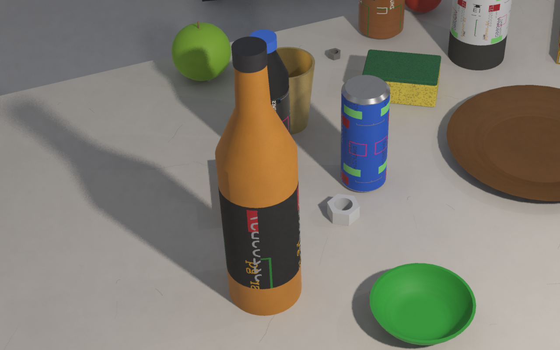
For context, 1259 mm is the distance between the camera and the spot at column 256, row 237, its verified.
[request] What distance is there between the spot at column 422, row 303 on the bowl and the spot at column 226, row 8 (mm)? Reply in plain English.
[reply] 3264 mm
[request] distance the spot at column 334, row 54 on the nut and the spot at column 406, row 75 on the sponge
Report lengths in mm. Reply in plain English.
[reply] I get 191 mm.
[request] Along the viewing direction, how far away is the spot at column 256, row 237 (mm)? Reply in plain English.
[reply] 1259 mm from the camera.
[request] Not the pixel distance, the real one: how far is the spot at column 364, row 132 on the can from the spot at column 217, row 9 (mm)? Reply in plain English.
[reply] I get 3087 mm.
